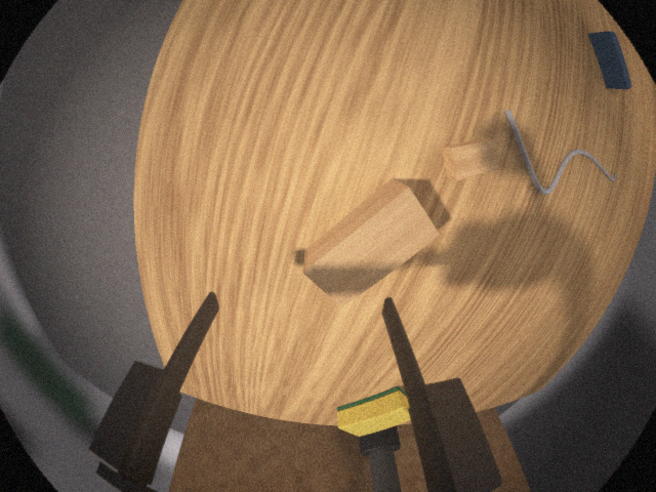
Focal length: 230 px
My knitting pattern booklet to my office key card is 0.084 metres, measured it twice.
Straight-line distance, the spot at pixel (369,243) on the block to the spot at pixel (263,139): 0.084 metres.
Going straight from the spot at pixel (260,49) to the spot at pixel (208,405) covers 0.611 metres.
